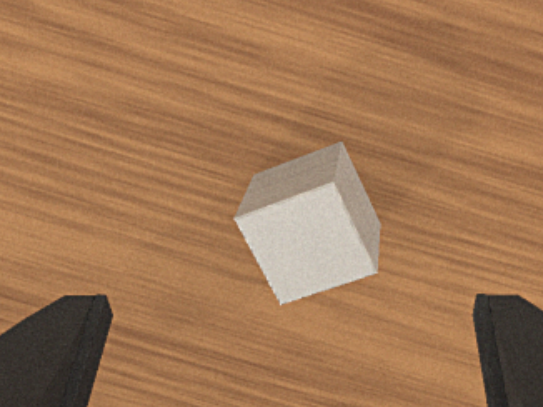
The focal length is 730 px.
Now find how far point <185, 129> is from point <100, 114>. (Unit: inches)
About 1in apart.
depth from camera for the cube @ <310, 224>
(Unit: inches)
7.4in, roughly.
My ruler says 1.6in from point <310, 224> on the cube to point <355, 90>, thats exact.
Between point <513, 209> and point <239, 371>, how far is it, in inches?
4.2in
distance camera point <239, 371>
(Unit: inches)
The camera is 10in from point <239, 371>.
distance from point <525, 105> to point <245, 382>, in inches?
Straight line: 5.1in.
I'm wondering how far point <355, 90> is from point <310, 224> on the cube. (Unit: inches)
1.6in
